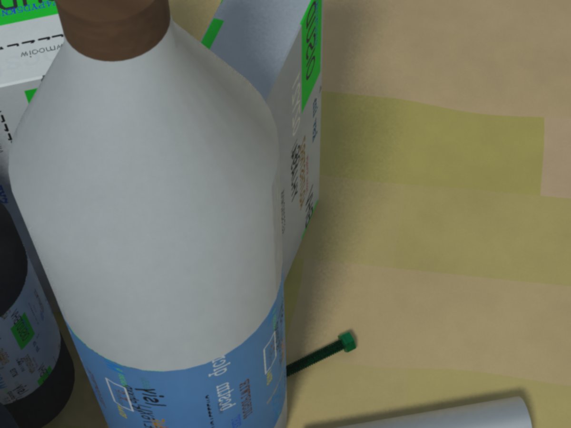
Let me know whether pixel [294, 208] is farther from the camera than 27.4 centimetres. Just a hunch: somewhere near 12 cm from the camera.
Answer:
yep
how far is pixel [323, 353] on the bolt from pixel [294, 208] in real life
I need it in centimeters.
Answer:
7.7
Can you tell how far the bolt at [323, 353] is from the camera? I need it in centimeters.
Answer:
56.6
